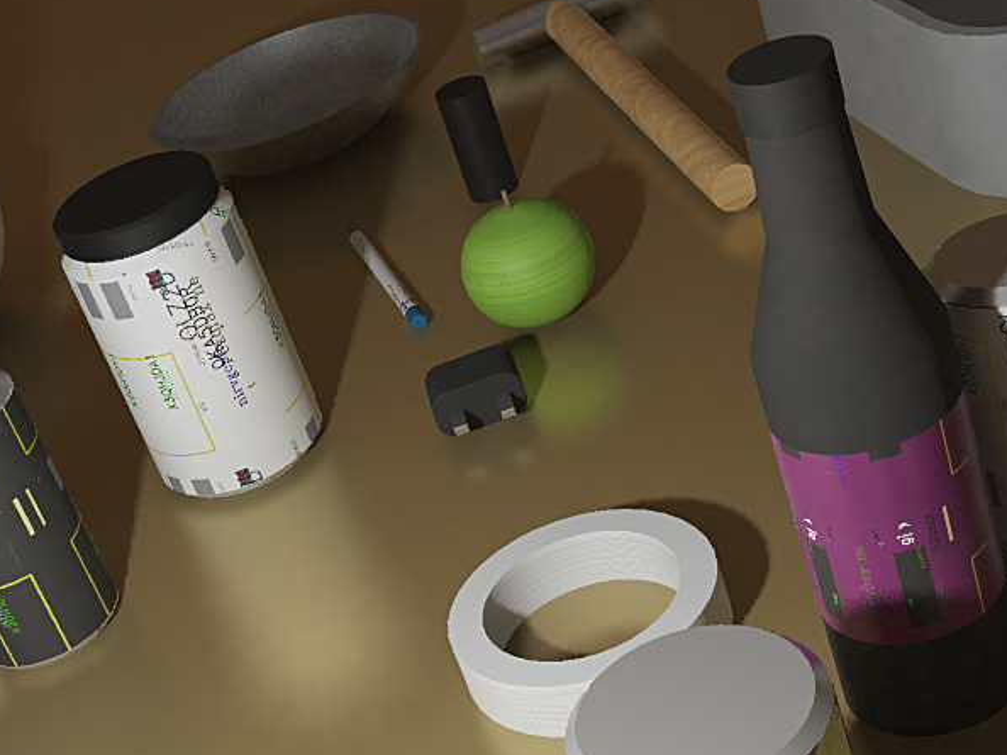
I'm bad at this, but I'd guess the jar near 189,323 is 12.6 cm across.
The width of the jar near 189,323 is 8 cm.
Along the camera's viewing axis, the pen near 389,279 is 106.2 cm out.
